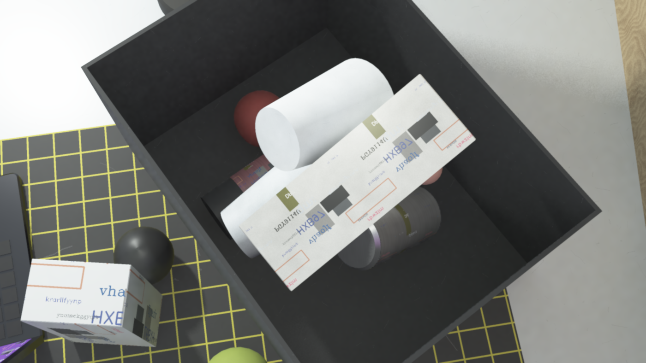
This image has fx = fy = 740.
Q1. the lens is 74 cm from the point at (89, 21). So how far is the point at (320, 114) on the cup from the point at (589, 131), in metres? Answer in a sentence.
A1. Going straight from the point at (320, 114) on the cup to the point at (589, 131) covers 0.335 meters.

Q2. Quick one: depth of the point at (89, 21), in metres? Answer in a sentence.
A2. The scene depth at the point at (89, 21) is 0.74 meters.

